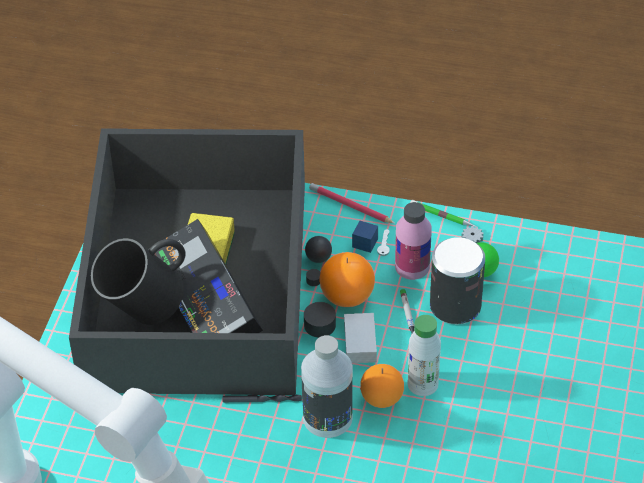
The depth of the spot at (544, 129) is 12.2 feet.
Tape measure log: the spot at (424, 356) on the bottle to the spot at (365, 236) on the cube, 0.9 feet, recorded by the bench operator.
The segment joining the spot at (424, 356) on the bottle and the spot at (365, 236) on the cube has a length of 0.9 feet.
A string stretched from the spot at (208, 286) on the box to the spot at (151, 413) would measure 1.5 feet.
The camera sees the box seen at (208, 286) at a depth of 7.7 feet.
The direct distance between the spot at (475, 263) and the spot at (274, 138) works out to 1.2 feet.
